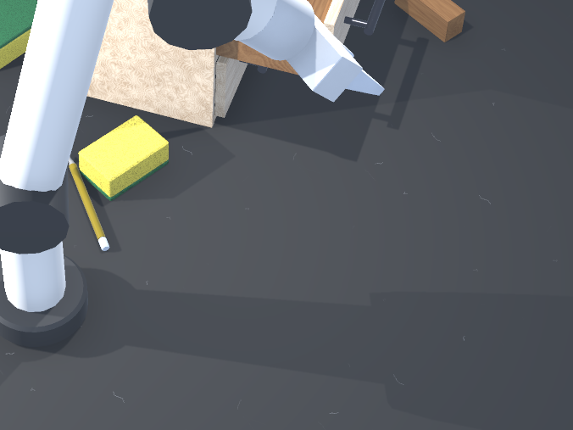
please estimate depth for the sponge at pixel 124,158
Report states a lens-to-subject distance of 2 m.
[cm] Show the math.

Depth ≈ 200.0 cm (given)
So the depth is 200.0 cm.
